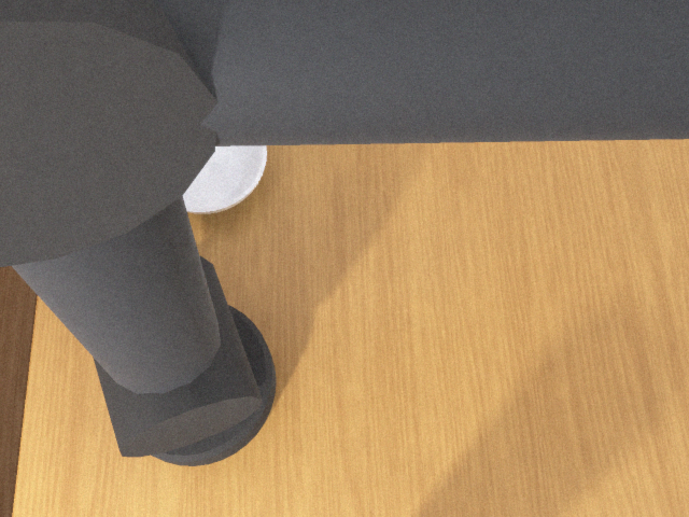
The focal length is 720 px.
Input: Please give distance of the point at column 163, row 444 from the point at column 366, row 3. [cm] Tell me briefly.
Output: From the point at column 163, row 444 to the point at column 366, row 3 it is 35.8cm.
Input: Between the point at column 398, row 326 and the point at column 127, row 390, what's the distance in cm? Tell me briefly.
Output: From the point at column 398, row 326 to the point at column 127, row 390 it is 22.2cm.
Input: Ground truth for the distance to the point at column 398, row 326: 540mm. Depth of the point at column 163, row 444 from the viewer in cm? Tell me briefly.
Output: The point at column 163, row 444 is at a depth of 43.4cm.
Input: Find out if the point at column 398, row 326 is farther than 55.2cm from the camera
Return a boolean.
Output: False
